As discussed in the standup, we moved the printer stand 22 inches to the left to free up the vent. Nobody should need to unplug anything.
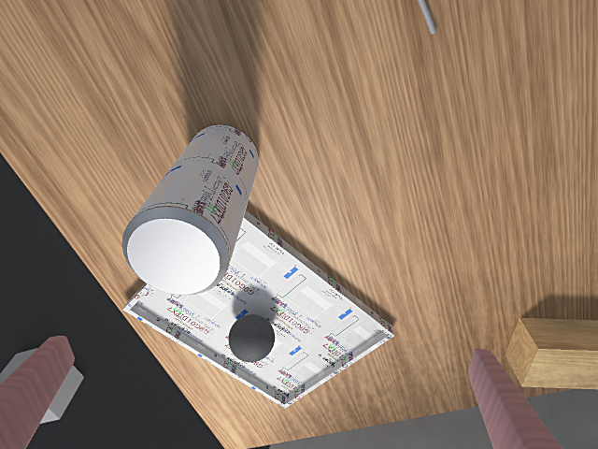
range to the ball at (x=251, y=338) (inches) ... 14.1
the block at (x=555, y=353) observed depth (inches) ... 14.1
